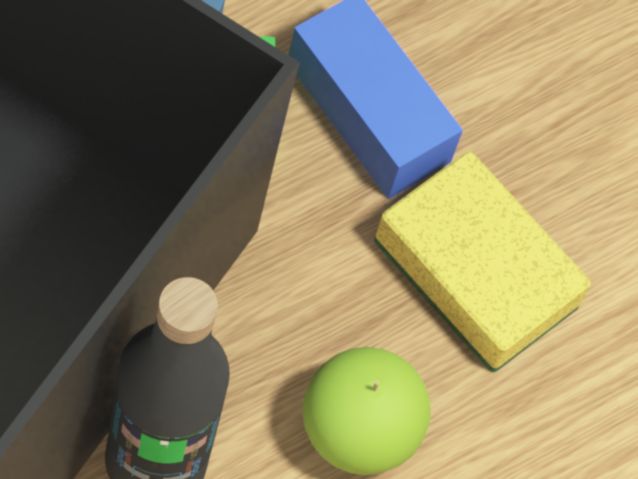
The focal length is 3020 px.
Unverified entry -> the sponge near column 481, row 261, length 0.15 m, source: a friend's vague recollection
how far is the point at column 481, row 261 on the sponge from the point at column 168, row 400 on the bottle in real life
about 0.27 m
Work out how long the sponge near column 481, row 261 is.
about 0.12 m
